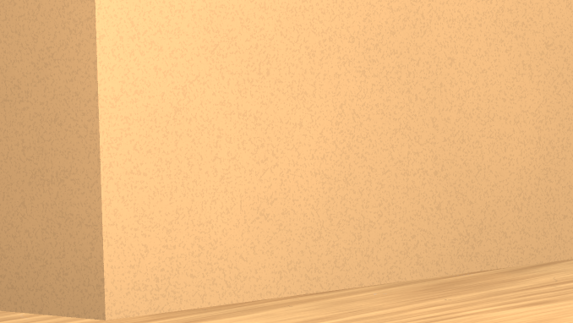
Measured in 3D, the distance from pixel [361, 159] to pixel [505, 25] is 7.3 centimeters.
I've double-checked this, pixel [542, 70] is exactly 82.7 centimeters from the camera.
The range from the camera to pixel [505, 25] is 81.6 centimeters.
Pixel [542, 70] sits 82.7 centimeters from the camera.
